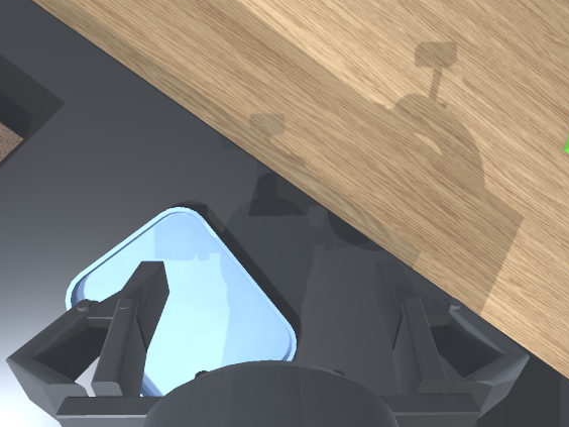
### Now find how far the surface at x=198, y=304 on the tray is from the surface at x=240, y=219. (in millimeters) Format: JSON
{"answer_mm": 74}

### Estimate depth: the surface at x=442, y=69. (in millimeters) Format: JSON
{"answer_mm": 1276}

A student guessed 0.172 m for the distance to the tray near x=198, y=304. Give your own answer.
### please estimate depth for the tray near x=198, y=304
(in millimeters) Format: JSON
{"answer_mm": 253}

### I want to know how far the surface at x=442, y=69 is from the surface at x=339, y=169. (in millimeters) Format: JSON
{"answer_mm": 599}

